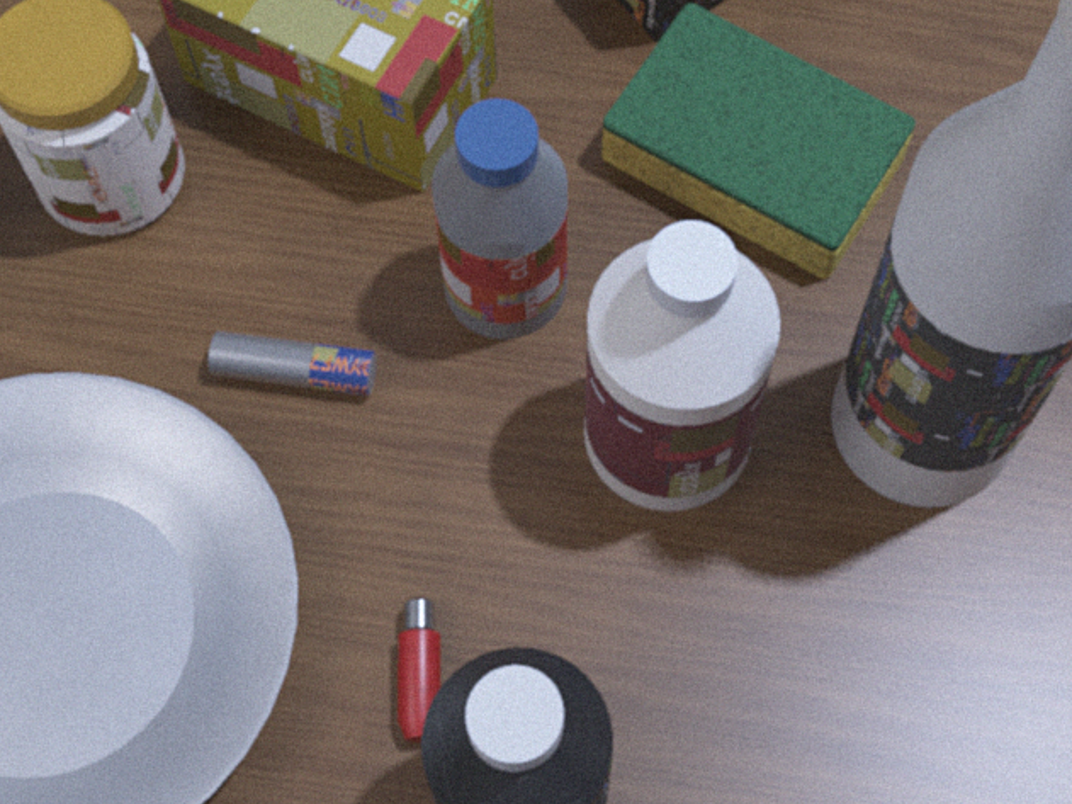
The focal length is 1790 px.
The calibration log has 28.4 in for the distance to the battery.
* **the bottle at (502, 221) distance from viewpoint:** 26.3 in
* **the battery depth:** 28.4 in
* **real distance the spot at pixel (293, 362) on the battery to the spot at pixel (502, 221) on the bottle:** 4.6 in
